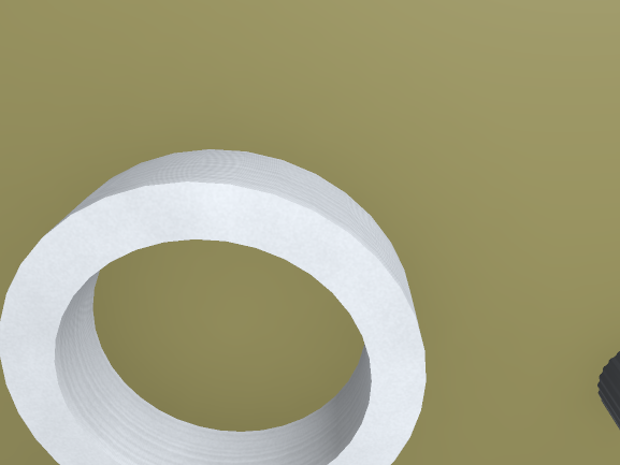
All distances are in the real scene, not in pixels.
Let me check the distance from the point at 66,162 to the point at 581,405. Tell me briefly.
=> It's about 157 millimetres.
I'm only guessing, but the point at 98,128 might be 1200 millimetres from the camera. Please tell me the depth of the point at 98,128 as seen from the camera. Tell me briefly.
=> Approximately 138 millimetres.
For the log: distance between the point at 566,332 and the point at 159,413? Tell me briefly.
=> I get 120 millimetres.
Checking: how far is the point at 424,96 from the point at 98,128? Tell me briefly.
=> Straight line: 77 millimetres.
